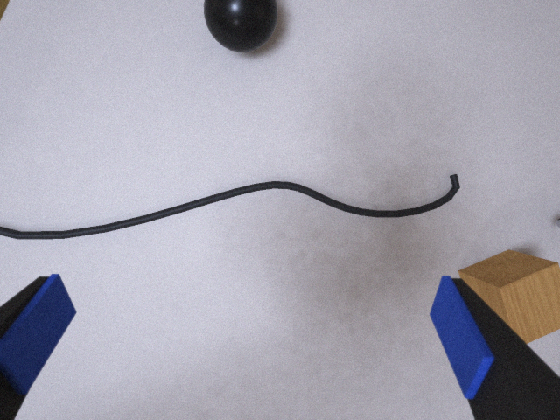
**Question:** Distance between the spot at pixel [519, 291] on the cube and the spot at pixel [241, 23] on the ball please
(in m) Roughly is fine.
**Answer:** ~0.31 meters

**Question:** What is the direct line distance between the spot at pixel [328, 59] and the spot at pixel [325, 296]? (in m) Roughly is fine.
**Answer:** ~0.21 meters

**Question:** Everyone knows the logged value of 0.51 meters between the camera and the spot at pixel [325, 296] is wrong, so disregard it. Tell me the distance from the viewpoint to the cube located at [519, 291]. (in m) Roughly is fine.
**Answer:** ~0.3 meters

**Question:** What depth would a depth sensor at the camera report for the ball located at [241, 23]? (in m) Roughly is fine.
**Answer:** ~0.26 meters

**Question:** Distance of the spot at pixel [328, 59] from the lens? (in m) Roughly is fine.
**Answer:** ~0.32 meters

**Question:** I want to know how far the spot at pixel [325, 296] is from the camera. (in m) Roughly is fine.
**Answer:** ~0.34 meters

